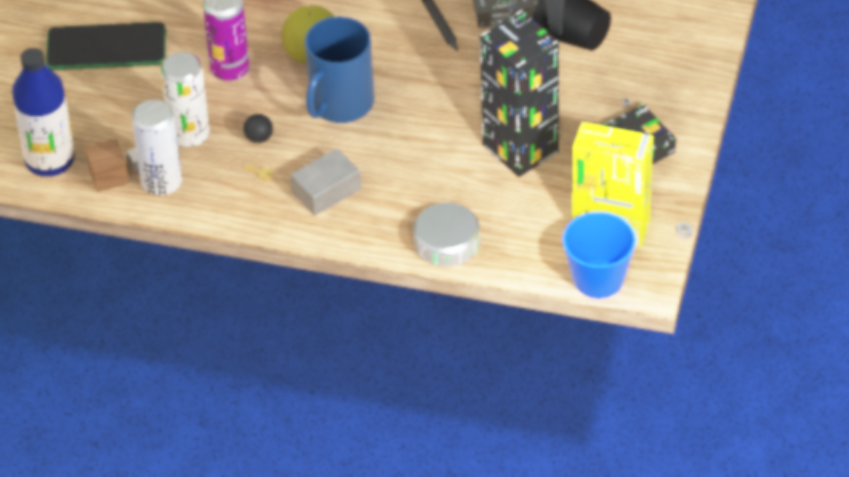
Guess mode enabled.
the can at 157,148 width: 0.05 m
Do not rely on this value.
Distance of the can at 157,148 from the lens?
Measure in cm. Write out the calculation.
Physical size ≈ 5.1 cm
Endpoints: (136, 150), (176, 144)
Apparent size = sqrt((176 - 136)^2 + (150 - 144)^2) = 40 px
Focal length ≈ 3280 px
Depth = focal length * physical size / apparent size = 3280 * 5.1 / 40 = 418.2 cm
